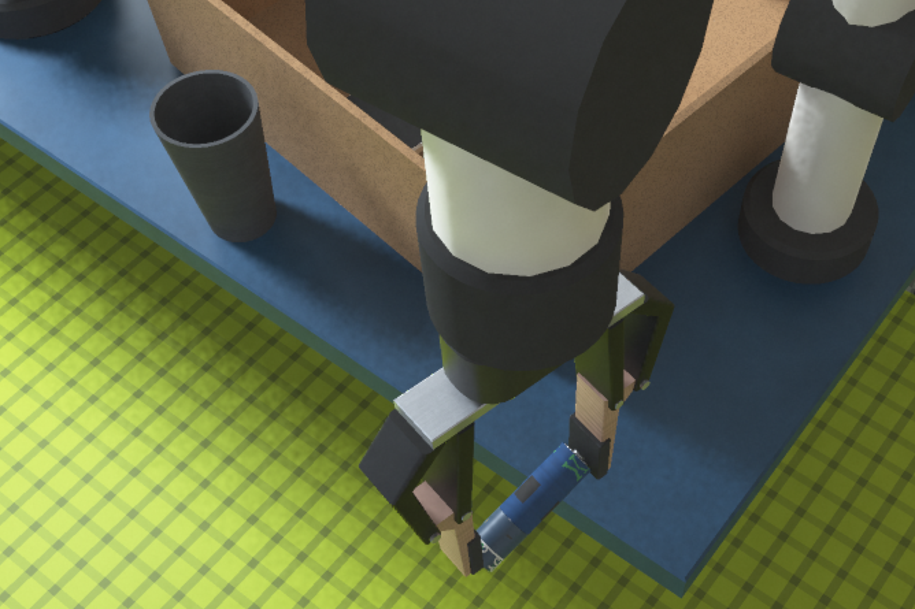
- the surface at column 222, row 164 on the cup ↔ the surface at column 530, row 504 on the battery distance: 366 mm
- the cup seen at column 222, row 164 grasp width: 60 mm
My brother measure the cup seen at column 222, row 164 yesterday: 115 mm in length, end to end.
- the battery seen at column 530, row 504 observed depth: 509 mm
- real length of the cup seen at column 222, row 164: 115 mm
